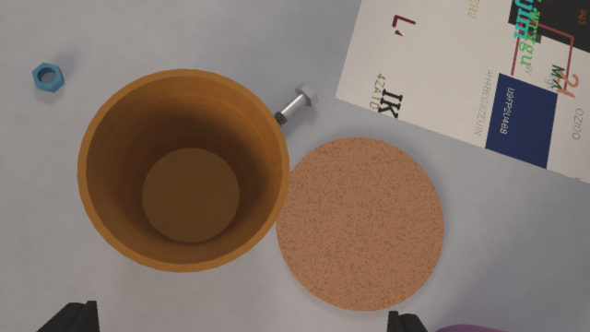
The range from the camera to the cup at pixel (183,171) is 259 mm.
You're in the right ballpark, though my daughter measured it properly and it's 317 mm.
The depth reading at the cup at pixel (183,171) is 317 mm.
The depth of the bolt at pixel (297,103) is 332 mm.
